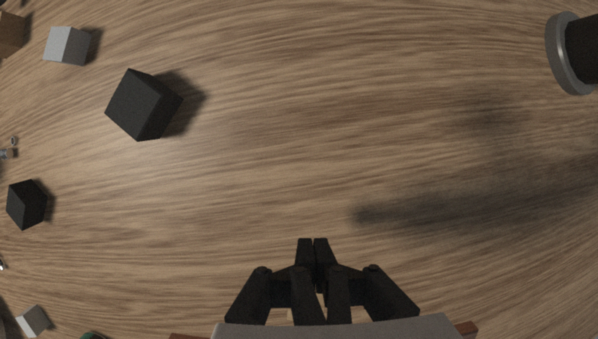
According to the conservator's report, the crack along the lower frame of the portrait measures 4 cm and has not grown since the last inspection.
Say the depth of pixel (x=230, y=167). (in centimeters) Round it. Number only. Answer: 20
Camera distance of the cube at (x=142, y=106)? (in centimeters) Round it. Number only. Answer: 16
